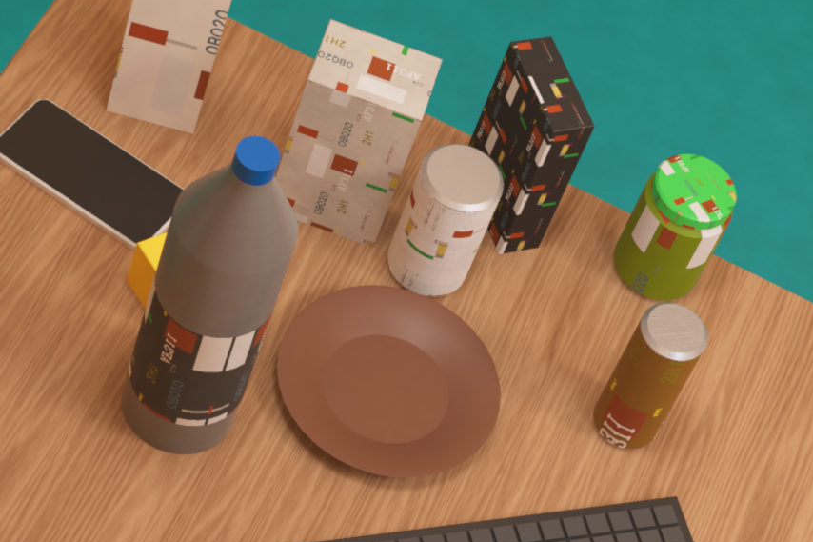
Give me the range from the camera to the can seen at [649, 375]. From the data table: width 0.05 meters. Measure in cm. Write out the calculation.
True span ~ 5.0 cm (your figure)
Edges: (620, 359), (678, 392)
Apparent span = sqrt((678 - 620)**2 + (392 - 359)**2) = 67 px
Focal length ~ 2800 px
Distance from the camera = focal length * true span / apparent span = 2800 * 5.0 / 67 = 209.0 cm
